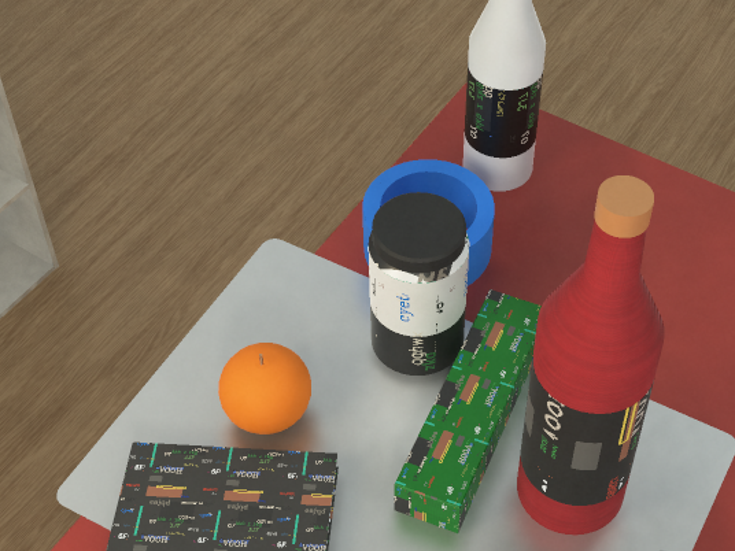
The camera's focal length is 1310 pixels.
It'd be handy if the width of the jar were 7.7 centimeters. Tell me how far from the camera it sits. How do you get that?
Physical size ≈ 6.8 cm
Edge pixels: (369, 283), (466, 283)
Apparent size = 466 - 369 = 97 px
Distance = focal length · physical size / apparent size = 1310 · 6.8 / 97 = 91.8 cm
